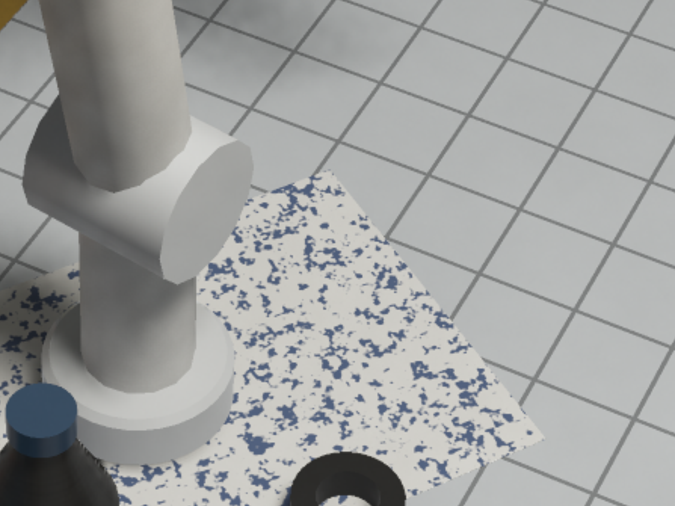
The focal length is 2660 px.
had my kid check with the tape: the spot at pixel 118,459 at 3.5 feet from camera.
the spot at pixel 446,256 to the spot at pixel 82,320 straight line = 0.6 feet
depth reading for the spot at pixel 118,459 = 3.5 feet
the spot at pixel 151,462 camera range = 3.5 feet
